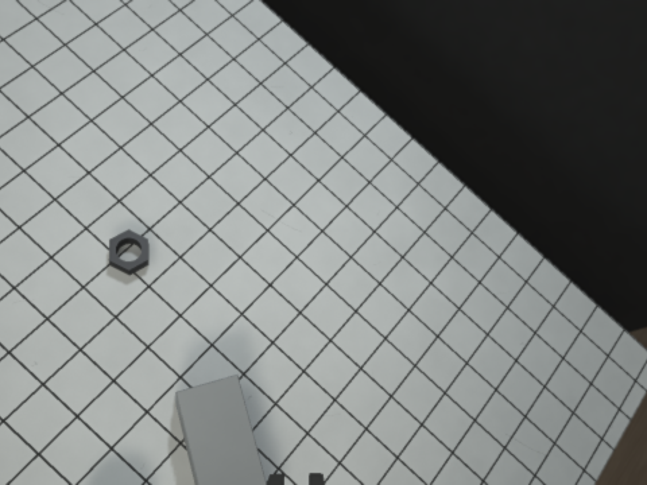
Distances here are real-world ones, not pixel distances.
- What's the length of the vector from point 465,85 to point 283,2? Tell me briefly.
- Straight-line distance, point 465,85 to point 283,2: 8.6 inches.
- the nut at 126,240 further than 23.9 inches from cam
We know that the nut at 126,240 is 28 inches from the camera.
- Yes.
